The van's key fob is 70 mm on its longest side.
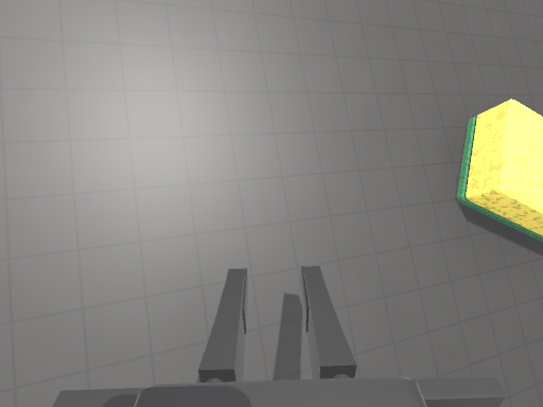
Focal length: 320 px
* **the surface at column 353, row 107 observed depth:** 197 mm
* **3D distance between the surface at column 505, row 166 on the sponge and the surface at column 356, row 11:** 134 mm
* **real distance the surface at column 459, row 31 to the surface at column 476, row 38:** 17 mm
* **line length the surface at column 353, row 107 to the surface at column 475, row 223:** 111 mm
